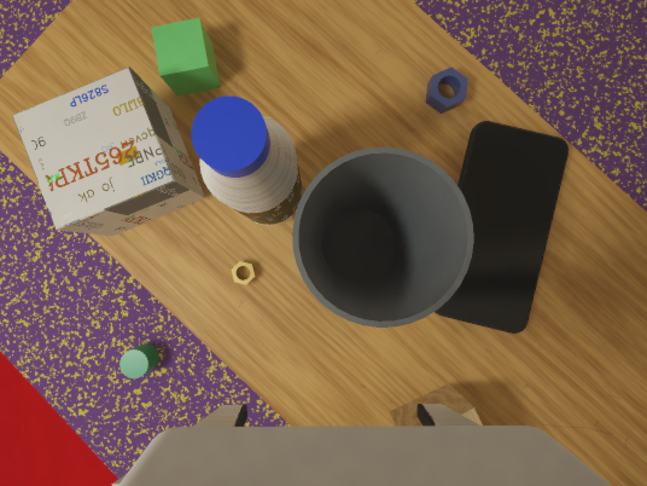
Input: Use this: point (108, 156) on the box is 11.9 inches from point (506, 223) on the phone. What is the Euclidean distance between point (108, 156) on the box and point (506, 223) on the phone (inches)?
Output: 11.9
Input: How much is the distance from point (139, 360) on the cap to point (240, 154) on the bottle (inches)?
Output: 8.6
